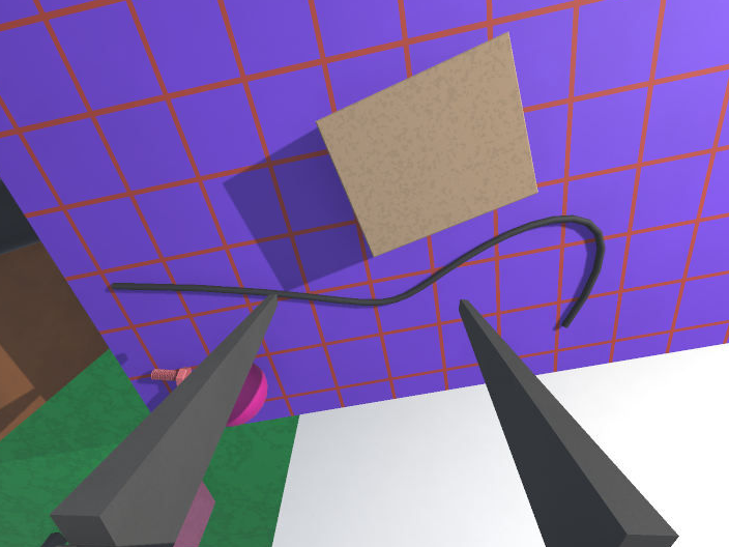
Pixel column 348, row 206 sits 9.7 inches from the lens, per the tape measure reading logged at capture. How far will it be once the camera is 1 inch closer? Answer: 8.7 inches
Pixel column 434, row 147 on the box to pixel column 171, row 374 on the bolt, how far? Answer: 11.8 inches
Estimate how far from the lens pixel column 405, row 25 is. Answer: 7.9 inches
